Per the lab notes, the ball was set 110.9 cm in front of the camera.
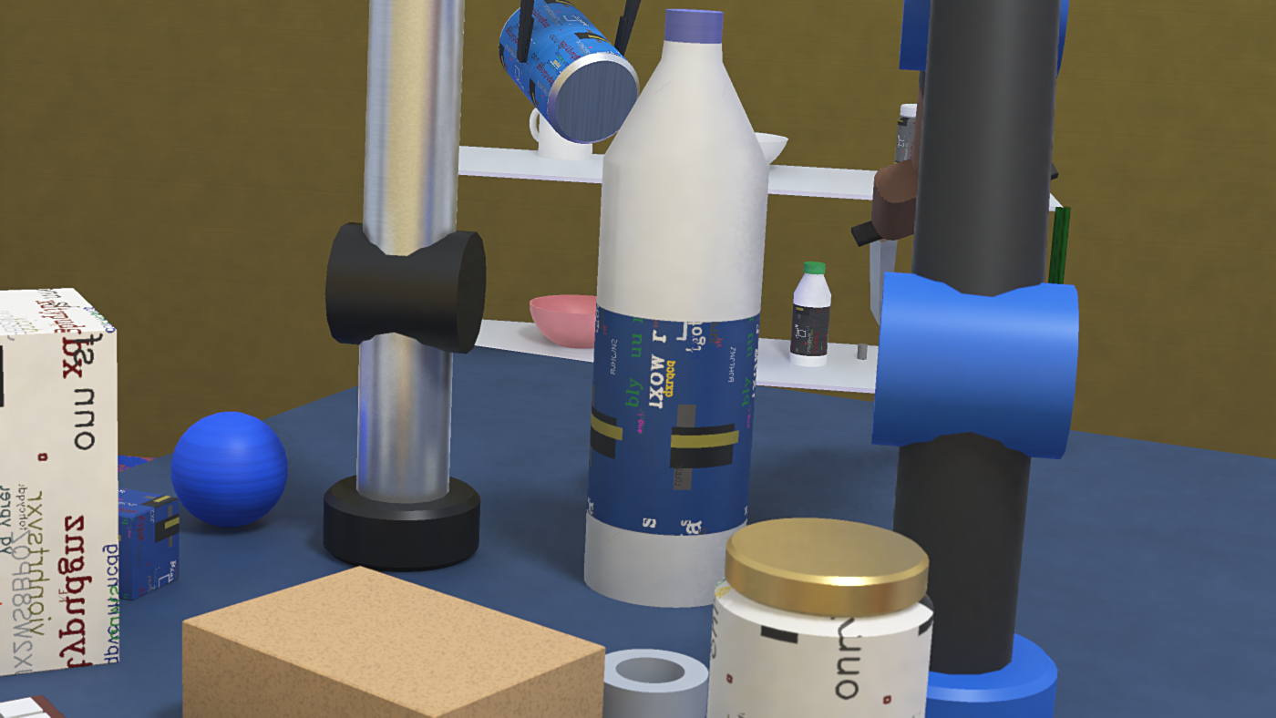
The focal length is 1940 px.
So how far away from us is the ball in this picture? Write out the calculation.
Distance ≈ 110.9 cm (given)
Answer: 110.9 cm
